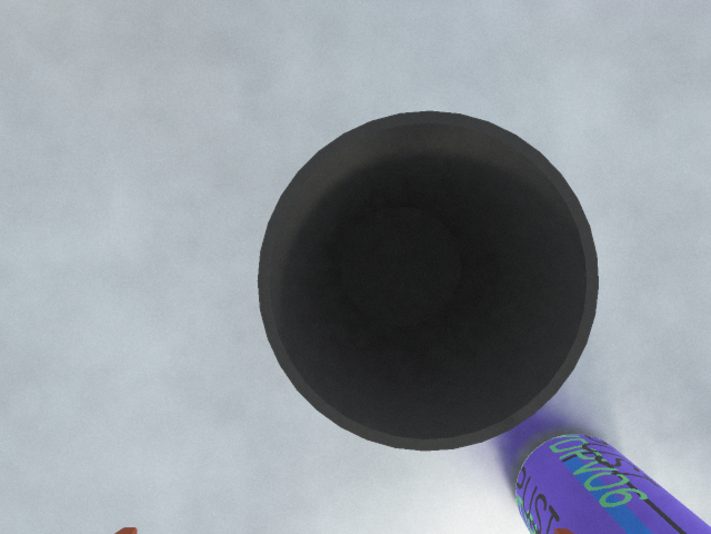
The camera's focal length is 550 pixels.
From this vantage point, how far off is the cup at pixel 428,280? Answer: About 24.5 centimetres
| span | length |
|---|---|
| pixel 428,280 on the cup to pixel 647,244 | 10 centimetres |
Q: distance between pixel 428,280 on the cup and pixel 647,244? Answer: 10 centimetres
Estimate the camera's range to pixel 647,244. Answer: About 24.7 centimetres
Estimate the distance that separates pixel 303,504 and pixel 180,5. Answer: About 23.5 centimetres
